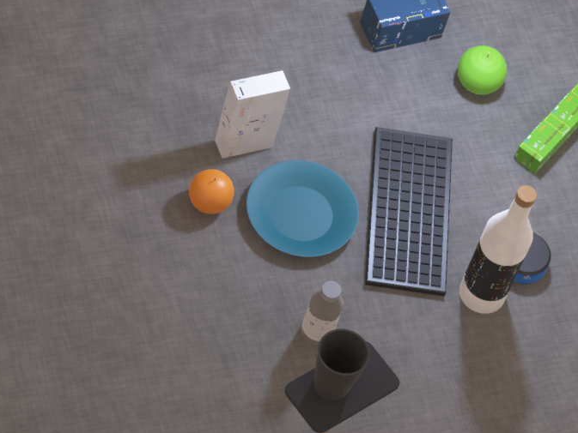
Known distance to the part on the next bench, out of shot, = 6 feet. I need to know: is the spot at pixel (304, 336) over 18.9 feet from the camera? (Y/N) N
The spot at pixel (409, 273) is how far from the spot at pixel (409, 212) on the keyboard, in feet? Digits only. 0.4
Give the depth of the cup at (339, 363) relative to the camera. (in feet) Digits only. 12.5
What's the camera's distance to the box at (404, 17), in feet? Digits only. 14.5
